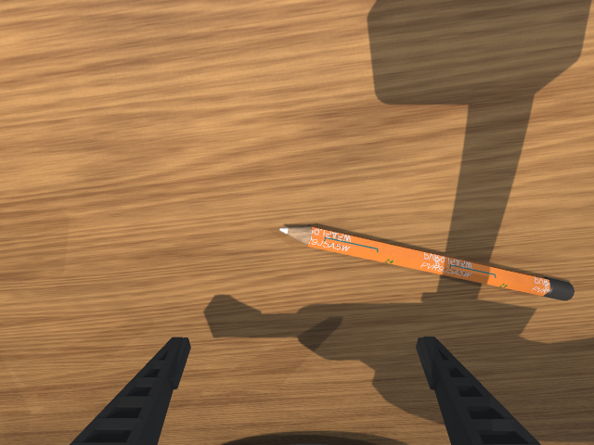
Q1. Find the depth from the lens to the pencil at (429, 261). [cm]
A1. 14.5 centimetres or so.

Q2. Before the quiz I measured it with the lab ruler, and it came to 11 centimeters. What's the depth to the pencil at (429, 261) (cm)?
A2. That's given as 11 centimetres.

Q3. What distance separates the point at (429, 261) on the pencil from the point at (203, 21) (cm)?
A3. I get 9.4 centimetres.

